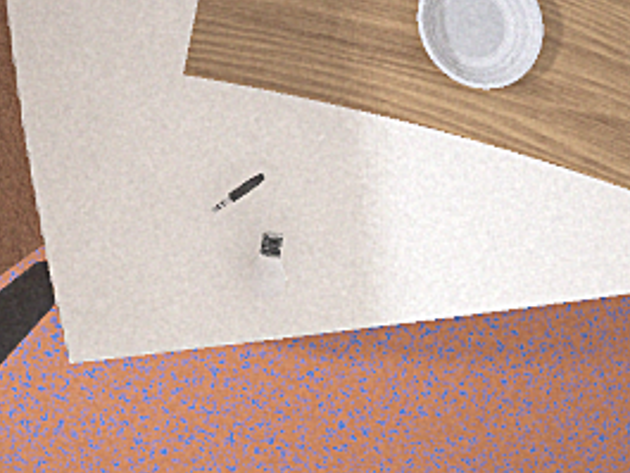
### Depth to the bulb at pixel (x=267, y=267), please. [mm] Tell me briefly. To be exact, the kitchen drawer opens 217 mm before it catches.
Roughly 393 mm from the viewpoint.

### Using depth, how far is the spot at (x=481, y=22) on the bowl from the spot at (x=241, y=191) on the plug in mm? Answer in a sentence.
I'd say 192 mm.

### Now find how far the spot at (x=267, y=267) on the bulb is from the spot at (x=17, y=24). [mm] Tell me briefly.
About 227 mm, straight-line.

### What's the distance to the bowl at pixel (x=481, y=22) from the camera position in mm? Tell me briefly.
Approximately 392 mm.

